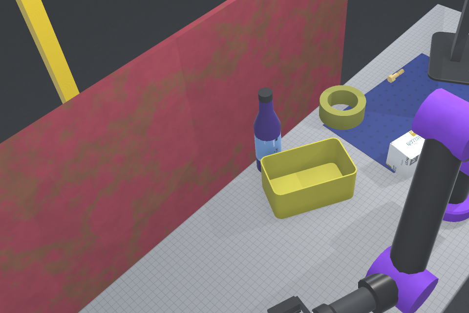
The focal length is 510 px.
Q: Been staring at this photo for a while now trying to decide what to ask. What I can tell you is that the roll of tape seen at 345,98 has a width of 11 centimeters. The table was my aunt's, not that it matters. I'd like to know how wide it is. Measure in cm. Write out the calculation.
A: True size ≈ 11.0 cm (your figure)
No estimate is needed, so the answer is 11.0 cm.
